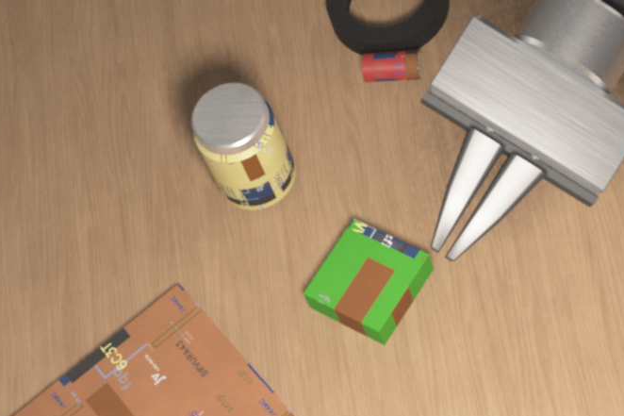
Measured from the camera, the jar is 4.6 ft away.
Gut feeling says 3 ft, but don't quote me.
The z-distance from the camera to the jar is 4.6 ft.
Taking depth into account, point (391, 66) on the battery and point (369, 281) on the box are 0.7 ft apart.
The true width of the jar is 0.2 ft.
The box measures 0.3 ft across.
